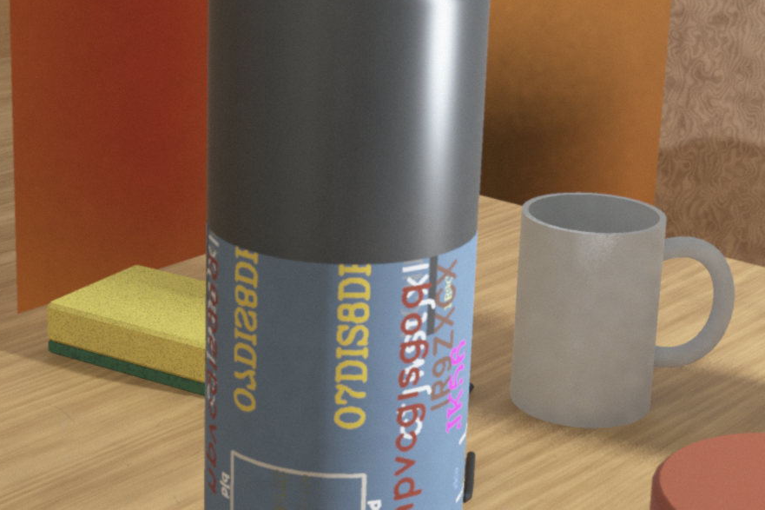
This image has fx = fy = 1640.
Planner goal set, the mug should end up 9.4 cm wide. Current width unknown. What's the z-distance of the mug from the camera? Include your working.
True size ~ 10.2 cm
Opposite edges: (516, 305), (730, 319)
Apparent size = sqrt((730 - 516)**2 + (319 - 305)**2) = 214 px
Depth = focal length * true size / apparent size = 1640 * 10.2 / 214 = 78.2 cm
